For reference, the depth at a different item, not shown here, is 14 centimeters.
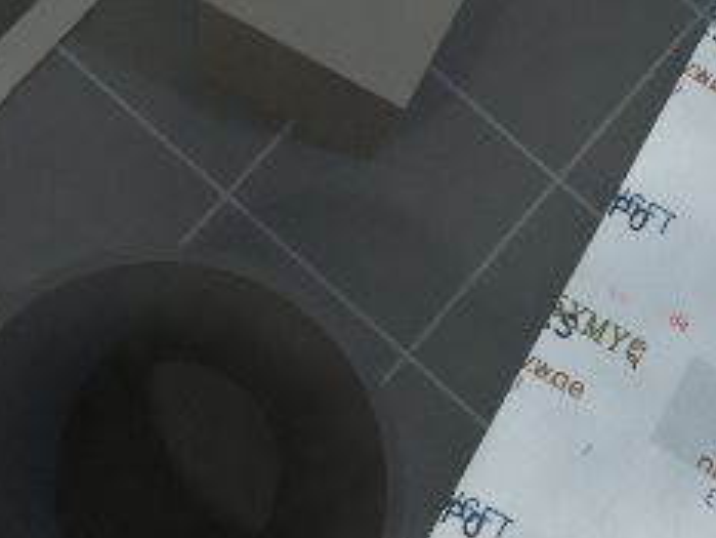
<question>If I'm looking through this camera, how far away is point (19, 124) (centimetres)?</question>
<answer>28.8</answer>
